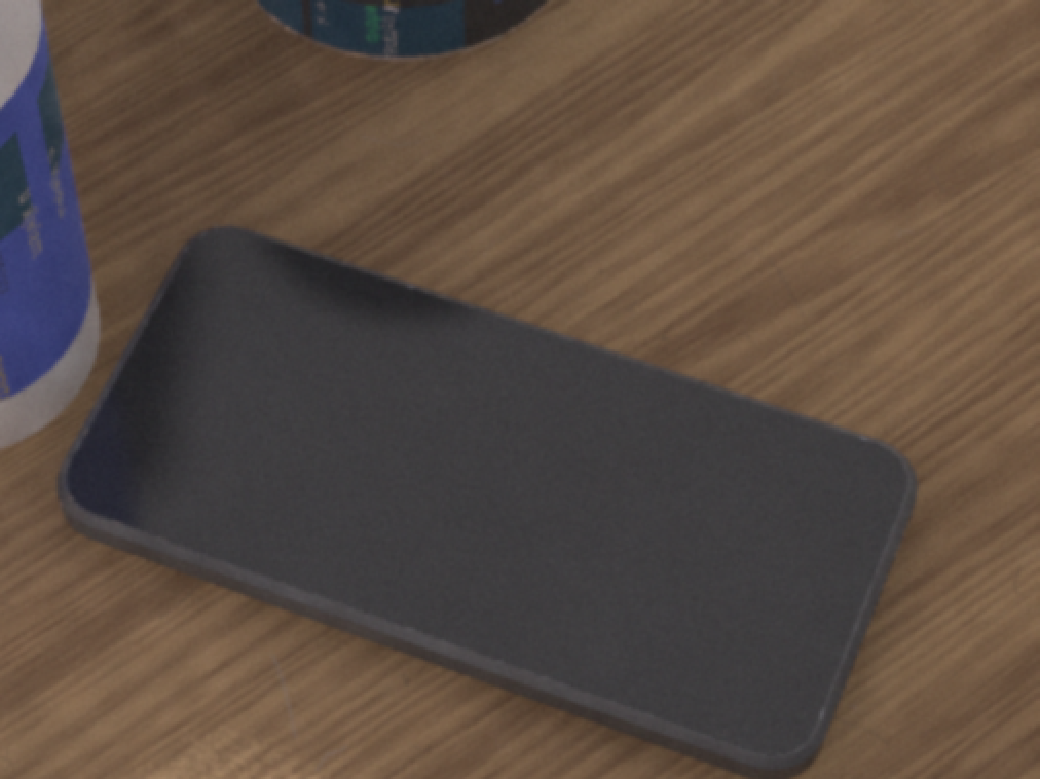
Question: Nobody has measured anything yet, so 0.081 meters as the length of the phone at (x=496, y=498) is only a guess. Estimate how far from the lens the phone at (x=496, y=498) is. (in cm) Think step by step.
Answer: Physical span ≈ 14.5 cm
Edges: (122, 357), (868, 628)
Span in the image = √((868 - 122)² + (628 - 357)²) = 794 px
Focal length ≈ 3020 px
Distance from the camera = focal length · physical span / span in the image = 3020 · 14.5 / 794 = 55.2 cm
